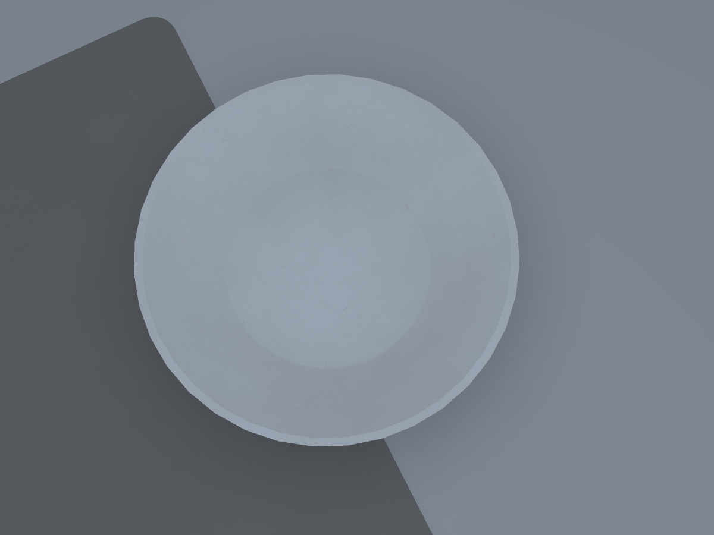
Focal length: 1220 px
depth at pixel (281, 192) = 470 mm.
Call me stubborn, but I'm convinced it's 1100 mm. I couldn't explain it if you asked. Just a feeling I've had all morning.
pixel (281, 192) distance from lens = 470 mm.
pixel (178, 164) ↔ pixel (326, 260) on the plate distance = 67 mm.
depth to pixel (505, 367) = 457 mm.
